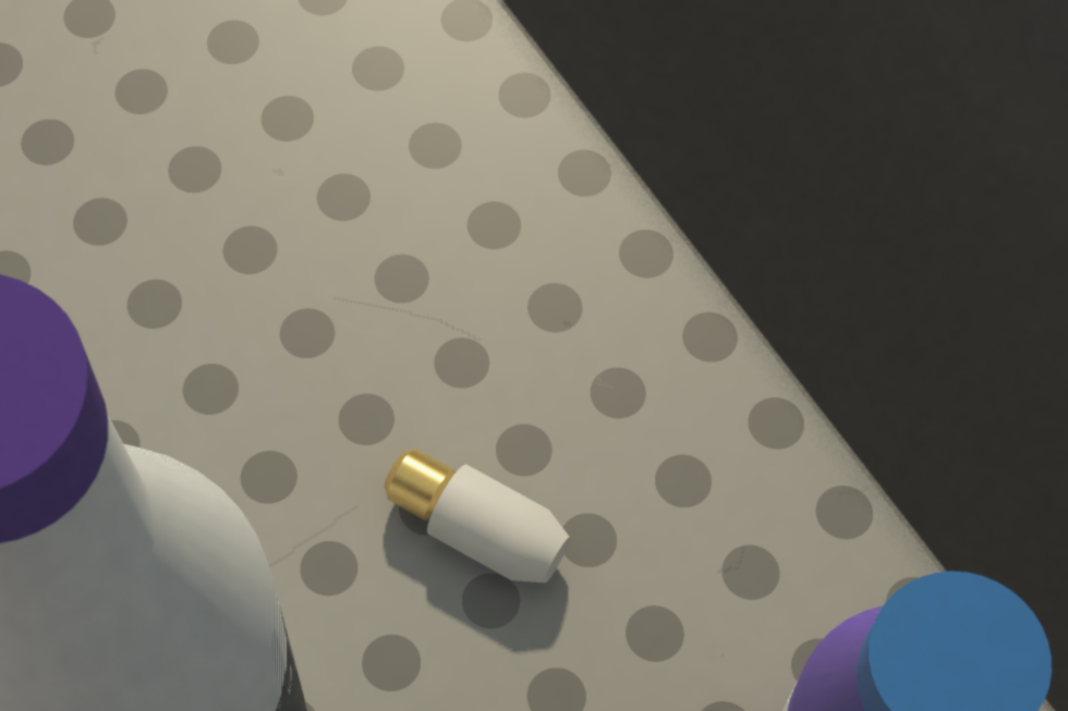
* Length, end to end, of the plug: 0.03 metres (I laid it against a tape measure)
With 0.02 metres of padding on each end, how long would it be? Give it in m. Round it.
0.07
